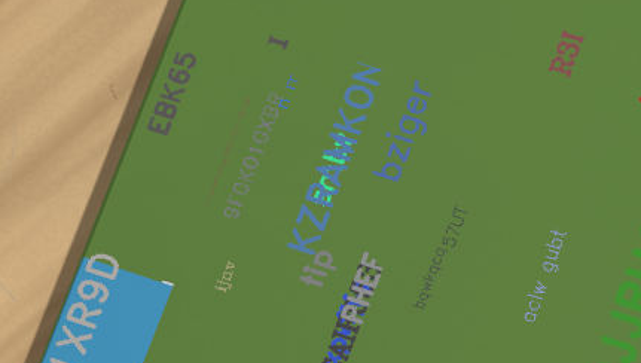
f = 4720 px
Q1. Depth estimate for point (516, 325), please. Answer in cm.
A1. 73.8

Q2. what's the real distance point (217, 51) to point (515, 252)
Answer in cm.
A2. 5.9

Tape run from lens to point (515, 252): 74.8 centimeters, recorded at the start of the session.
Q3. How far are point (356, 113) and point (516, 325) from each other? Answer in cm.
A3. 4.4

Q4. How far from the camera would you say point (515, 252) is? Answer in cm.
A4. 74.8

